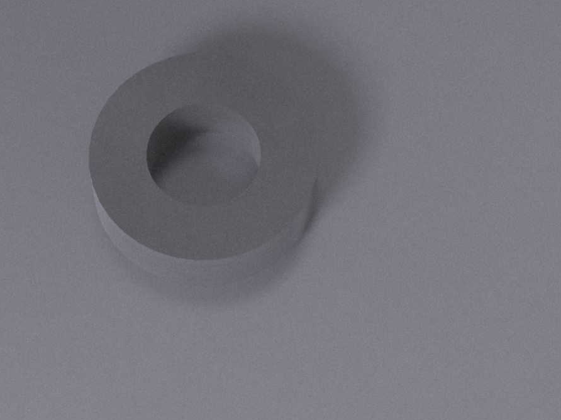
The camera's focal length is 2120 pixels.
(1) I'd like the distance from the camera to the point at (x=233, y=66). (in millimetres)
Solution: Looks like 603 millimetres.
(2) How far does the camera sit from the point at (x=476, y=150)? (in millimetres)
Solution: The depth is 614 millimetres.
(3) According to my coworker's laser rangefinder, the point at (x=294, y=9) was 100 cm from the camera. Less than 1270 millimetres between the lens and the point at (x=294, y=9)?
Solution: Yes.
